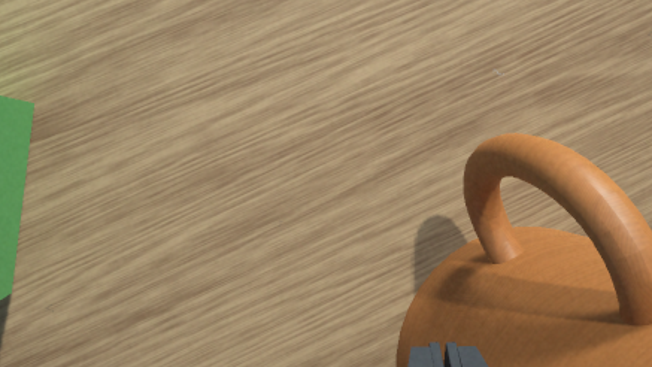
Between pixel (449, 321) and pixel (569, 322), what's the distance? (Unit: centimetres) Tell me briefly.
Looks like 5 centimetres.
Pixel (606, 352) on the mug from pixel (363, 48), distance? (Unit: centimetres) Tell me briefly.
Estimated: 12 centimetres.
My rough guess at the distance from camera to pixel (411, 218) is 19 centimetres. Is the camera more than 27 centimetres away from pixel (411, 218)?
Nope.
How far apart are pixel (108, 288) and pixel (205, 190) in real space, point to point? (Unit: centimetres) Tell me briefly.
Around 4 centimetres, point to point.
